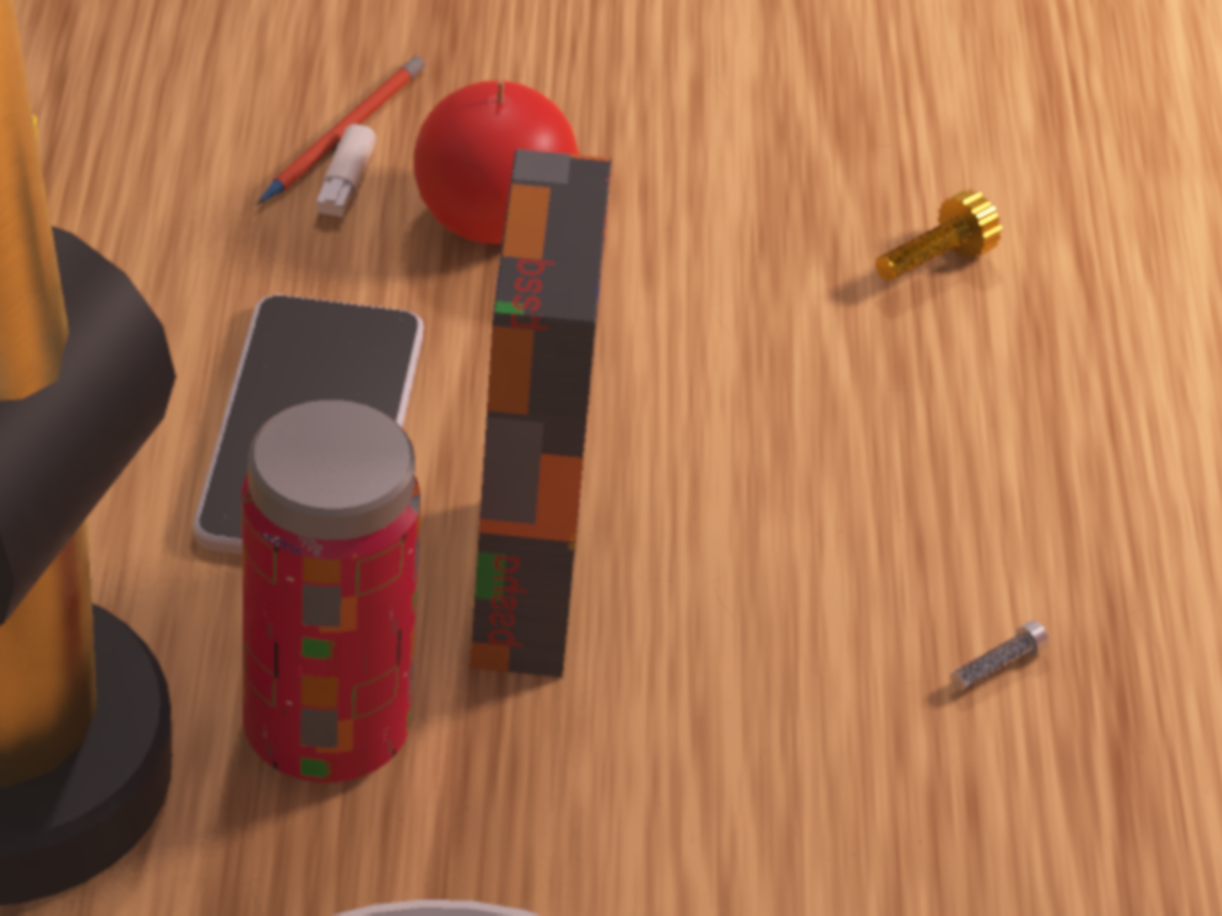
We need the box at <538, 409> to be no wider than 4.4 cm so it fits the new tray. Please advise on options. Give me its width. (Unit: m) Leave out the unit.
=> 0.035
